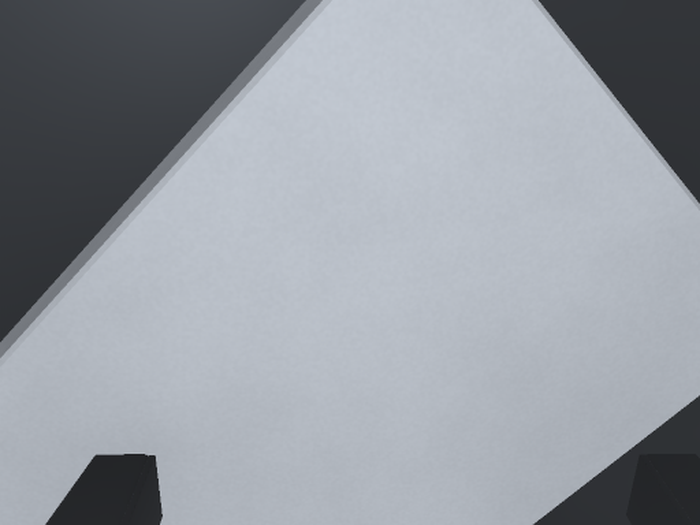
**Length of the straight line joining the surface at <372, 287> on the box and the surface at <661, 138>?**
I'd say 67 mm.

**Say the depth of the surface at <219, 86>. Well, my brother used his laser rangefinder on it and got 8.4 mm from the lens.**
About 110 mm, going by the photo. Is 8.4 mm a typo?

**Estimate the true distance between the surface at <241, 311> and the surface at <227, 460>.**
Roughly 28 mm in a straight line.

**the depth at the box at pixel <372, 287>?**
97 mm, roughly.

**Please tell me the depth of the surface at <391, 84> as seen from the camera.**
Approximately 85 mm.

